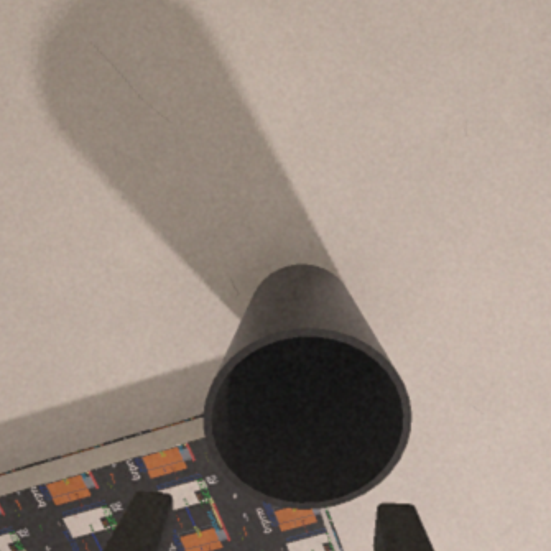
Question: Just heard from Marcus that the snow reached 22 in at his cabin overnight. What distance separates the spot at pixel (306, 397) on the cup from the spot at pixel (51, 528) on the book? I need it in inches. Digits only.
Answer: 6.1

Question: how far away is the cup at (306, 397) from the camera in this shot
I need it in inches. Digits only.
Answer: 11.6

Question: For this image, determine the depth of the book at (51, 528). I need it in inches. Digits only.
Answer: 13.3

